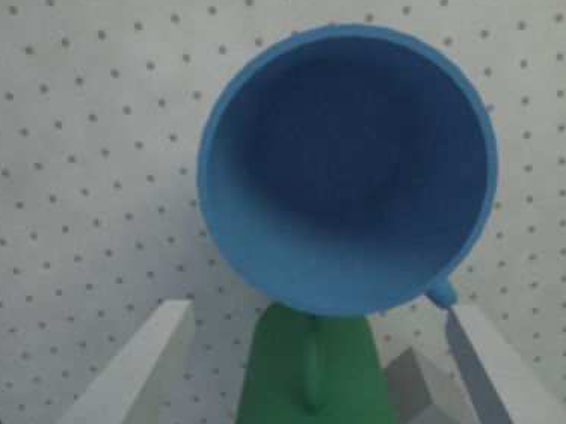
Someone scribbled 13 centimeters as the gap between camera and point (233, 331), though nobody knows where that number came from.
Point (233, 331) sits 26 centimeters from the camera.
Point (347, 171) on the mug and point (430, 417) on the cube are 14.8 centimeters apart.
